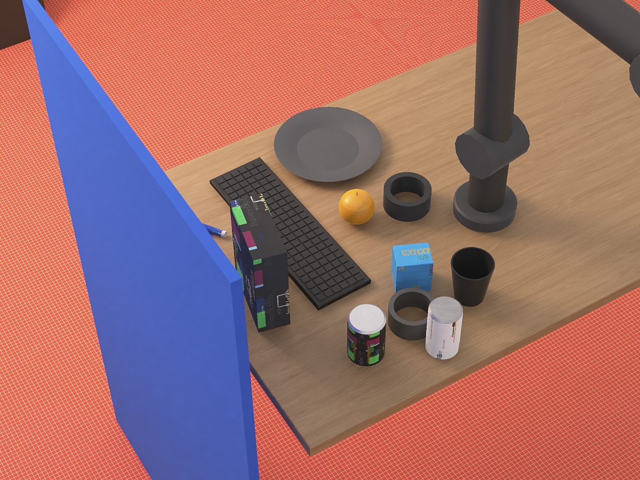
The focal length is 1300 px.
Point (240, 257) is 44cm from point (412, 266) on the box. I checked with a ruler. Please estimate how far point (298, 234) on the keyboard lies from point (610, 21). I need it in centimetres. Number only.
106
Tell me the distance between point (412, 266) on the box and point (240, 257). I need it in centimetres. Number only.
44
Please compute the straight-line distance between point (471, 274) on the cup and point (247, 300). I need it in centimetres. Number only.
59
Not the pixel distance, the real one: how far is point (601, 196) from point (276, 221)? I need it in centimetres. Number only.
91
